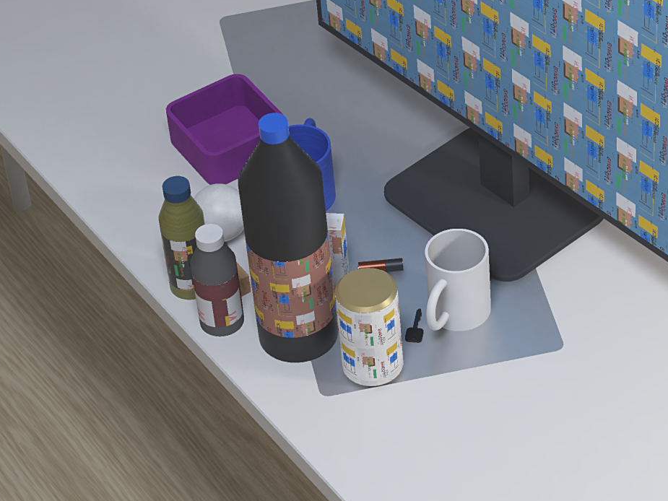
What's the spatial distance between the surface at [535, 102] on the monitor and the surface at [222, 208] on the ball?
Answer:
Close to 1.3 feet.
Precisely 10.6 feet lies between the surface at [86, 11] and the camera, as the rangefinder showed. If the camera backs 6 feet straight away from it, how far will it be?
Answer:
It works out to 16.6 feet.
